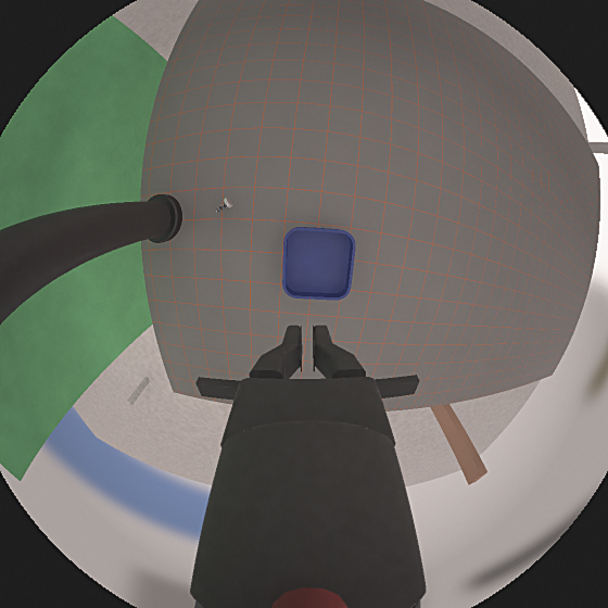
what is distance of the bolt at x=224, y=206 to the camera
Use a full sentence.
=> The distance from the camera to the bolt at x=224, y=206 is 30.6 centimeters.
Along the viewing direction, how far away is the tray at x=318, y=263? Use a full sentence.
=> Measured from the camera, the tray at x=318, y=263 is 35.4 centimeters away.
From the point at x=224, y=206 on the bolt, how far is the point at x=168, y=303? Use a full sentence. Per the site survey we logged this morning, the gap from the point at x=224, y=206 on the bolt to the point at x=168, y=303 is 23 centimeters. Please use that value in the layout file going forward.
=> A straight line from the point at x=224, y=206 on the bolt to the point at x=168, y=303 would be 23 centimeters long.
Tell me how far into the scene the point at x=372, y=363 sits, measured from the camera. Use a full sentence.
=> Seen from the camera, the point at x=372, y=363 lies at a depth of 44.2 centimeters.
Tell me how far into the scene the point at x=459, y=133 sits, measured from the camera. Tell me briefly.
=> The point at x=459, y=133 is at a depth of 24.6 centimeters.
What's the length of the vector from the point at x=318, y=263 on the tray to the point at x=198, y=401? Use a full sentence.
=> As the crow flies, the point at x=318, y=263 on the tray to the point at x=198, y=401 is 203.7 centimeters.
